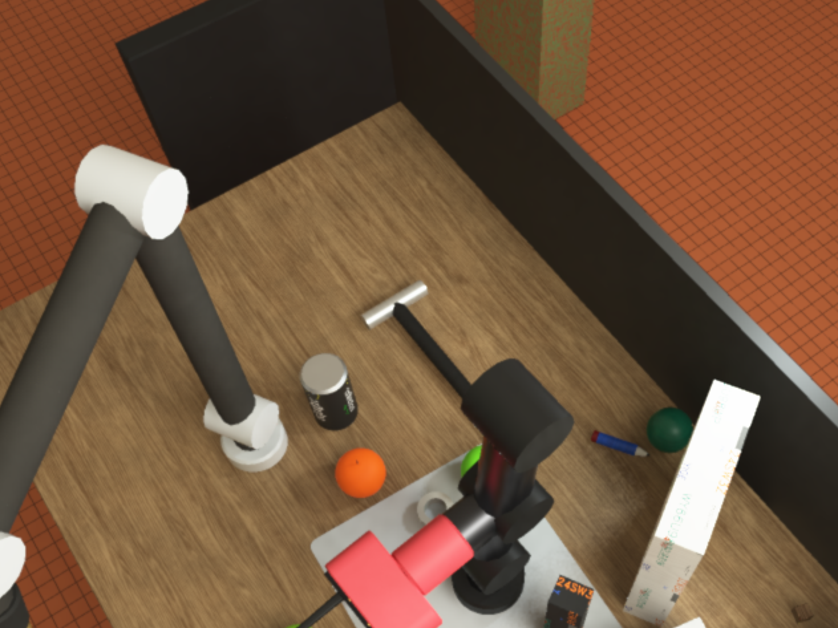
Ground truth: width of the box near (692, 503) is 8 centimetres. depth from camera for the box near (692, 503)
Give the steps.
Actual size = 8.0 cm, as given
Edge pixels: (667, 495), (718, 514)
Size in pixels = sqrt((718 - 667)^2 + (514 - 495)^2) = 54 px
Focal length ≈ 950 px
Depth = focal length * actual size / size in pixels = 950 * 8.0 / 54 = 140.7 cm
